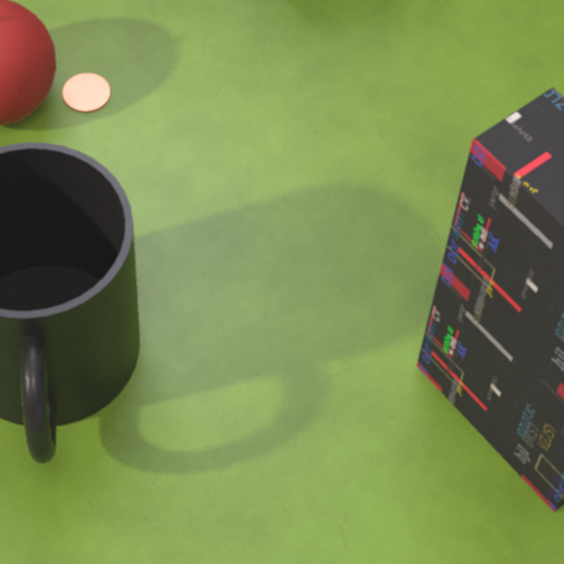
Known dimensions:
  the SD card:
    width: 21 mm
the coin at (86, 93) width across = 23 mm
